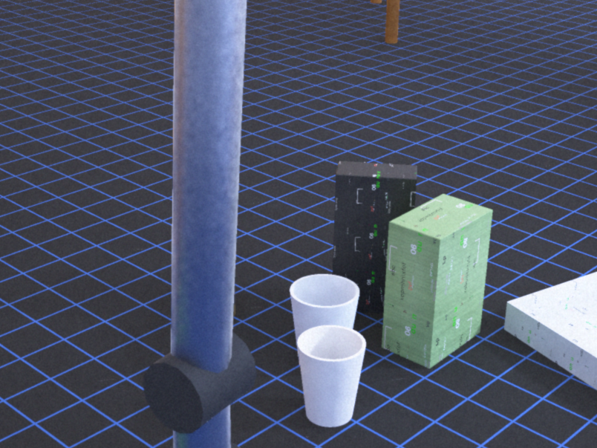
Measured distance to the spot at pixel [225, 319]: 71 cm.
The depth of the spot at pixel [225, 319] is 71 cm.
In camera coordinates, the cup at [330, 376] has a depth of 84 cm.
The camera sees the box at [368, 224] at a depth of 101 cm.
